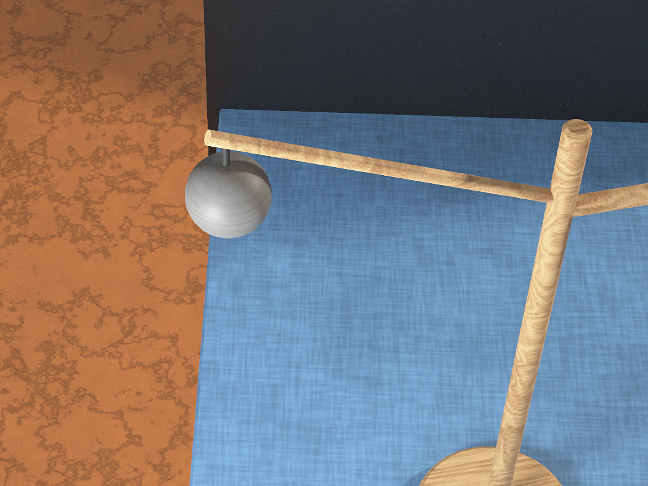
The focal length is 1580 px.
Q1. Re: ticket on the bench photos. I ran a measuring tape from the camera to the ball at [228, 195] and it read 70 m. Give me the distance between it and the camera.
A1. It looks closer to 70.4 centimeters, so I'd double-check that 70 m.

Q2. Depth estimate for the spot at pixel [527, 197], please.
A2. 76.9 centimeters.

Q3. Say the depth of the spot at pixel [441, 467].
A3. 102.6 centimeters.

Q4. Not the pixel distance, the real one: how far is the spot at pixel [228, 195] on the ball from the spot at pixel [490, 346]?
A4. 44.5 centimeters.

